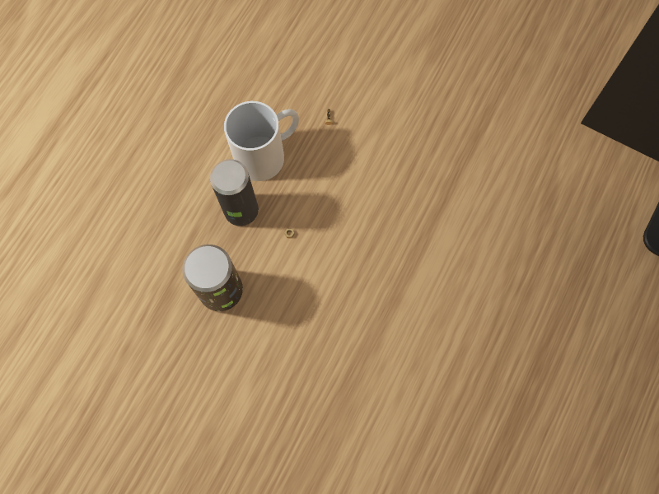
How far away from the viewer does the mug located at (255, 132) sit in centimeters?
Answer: Roughly 115.2 centimeters
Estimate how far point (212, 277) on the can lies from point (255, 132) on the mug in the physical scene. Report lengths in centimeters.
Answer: Roughly 28.6 centimeters
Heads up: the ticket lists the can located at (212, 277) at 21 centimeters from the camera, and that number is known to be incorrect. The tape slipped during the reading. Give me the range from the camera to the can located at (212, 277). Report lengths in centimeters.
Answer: Roughly 97.1 centimeters
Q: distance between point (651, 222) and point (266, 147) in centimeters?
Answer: Roughly 58.2 centimeters
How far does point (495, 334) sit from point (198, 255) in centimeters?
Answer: Roughly 43.6 centimeters
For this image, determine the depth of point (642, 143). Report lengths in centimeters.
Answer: Roughly 102.1 centimeters
